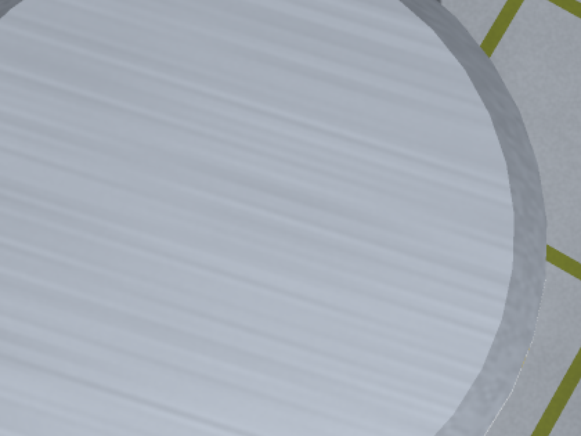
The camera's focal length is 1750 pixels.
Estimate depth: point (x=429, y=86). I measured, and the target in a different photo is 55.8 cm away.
Somewhere near 19.1 cm.

